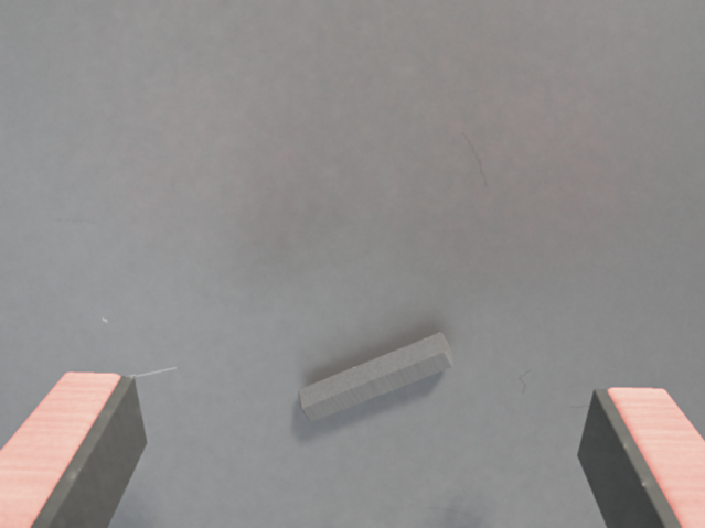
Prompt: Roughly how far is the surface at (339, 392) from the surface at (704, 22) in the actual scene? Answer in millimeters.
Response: approx. 95 mm

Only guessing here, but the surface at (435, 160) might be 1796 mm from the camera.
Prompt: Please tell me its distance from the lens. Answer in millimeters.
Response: approx. 109 mm

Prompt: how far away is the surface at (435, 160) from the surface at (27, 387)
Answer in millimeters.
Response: approx. 105 mm

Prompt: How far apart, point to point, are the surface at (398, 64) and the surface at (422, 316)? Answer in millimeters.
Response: approx. 51 mm

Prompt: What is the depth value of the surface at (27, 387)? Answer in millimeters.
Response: approx. 135 mm

